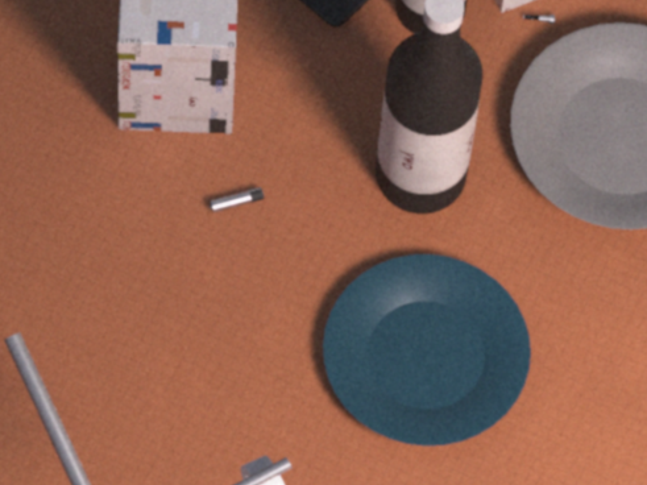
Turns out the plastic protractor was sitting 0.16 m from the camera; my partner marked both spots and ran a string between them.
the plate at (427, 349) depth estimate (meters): 3.45
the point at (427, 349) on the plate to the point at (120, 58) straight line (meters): 0.34
